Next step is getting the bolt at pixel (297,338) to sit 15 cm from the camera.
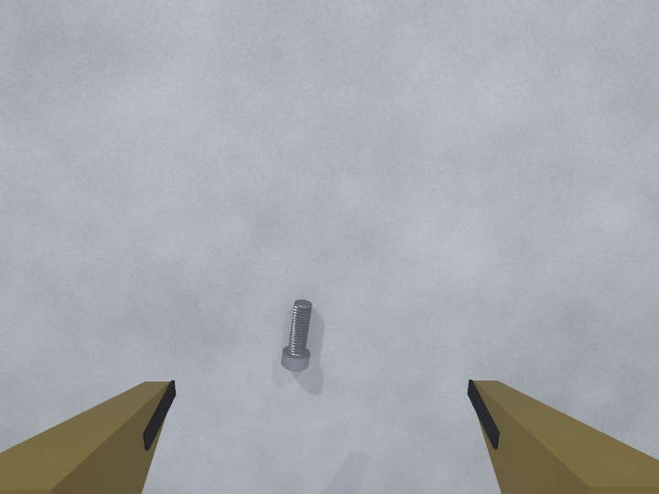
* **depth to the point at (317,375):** 16.7 cm
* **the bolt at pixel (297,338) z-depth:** 15.6 cm
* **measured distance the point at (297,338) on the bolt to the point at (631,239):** 11.1 cm
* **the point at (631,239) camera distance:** 15.2 cm
